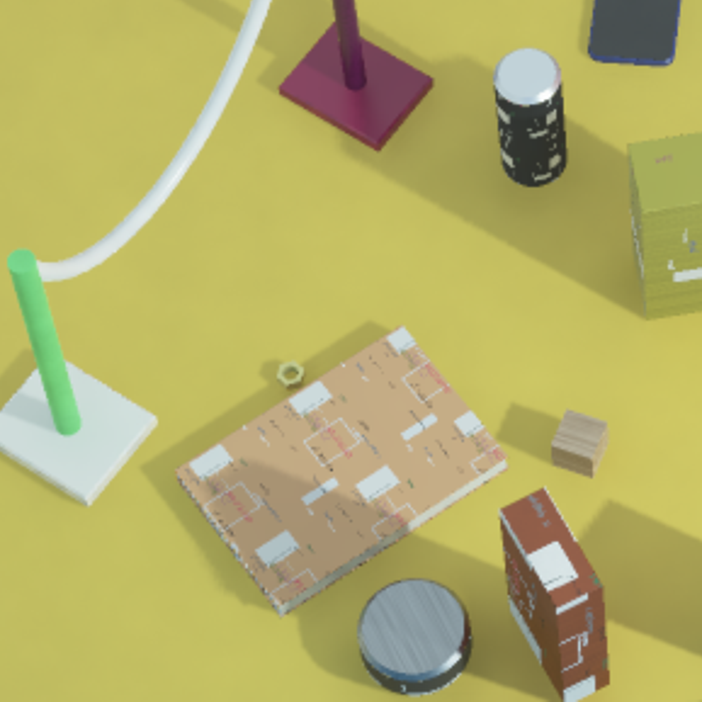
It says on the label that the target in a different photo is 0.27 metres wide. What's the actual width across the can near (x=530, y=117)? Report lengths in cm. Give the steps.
Depth ≈ 343.6 cm
Edge pixels: (500, 120), (563, 114)
Span in pixels = sqrt((563 - 500)^2 + (120 - 114)^2) = 63 px
Focal length ≈ 4370 px
Real span = depth * span in pixels / focal length = 343.6 * 63 / 4370 = 5.0 cm
